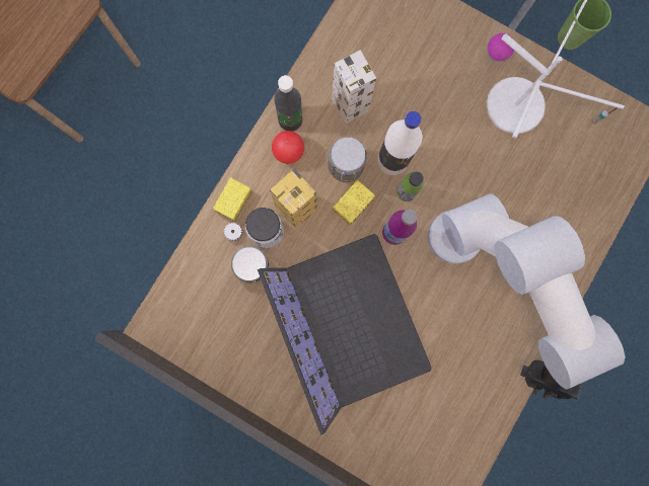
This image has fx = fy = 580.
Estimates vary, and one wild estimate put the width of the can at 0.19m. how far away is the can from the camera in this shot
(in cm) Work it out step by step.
Actual size: about 8.5 cm
Opposite edges: (231, 264), (268, 264)
Apparent size = 268 - 231 = 37 px
Distance from the camera = focal length * actual size / apparent size = 580 * 8.5 / 37 = 133.2 cm
